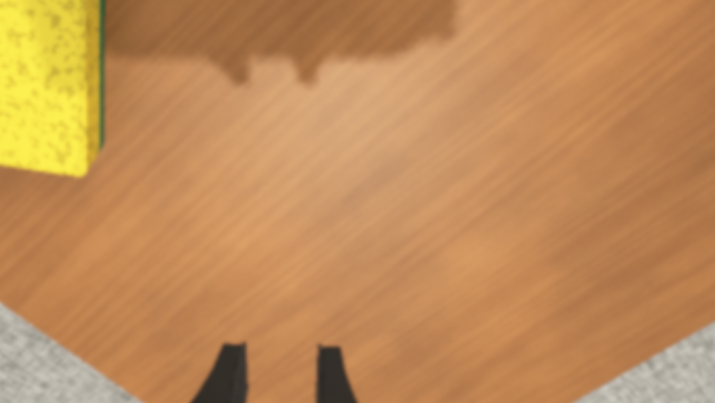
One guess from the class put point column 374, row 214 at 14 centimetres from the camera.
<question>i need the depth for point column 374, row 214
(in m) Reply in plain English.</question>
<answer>0.268m from the camera.</answer>
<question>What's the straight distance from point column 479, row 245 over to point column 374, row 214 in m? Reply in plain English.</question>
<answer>Around 0.045m, point to point.</answer>
